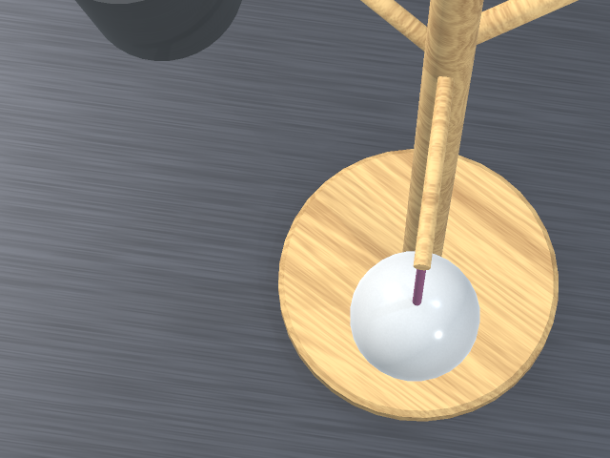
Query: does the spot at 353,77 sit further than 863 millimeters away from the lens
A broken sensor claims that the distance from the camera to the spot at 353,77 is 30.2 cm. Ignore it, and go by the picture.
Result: Yes.
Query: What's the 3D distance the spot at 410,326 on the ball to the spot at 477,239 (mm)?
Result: 265
